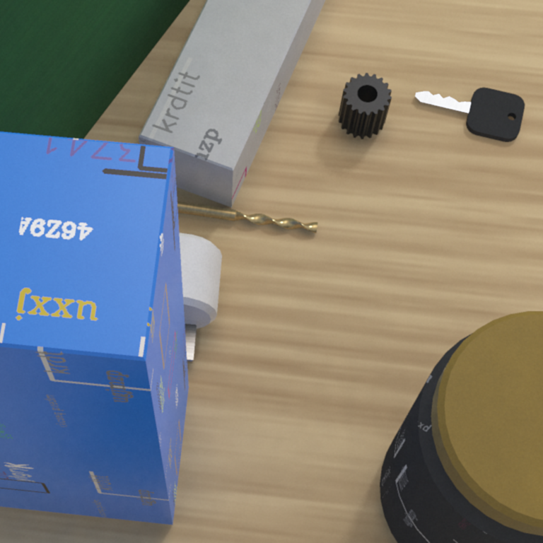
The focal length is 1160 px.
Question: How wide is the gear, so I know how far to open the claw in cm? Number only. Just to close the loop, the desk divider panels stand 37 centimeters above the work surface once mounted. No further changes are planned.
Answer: 2.2

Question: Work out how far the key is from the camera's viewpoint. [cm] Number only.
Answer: 54.7

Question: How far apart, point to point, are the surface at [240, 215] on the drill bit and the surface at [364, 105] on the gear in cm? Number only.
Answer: 7.6

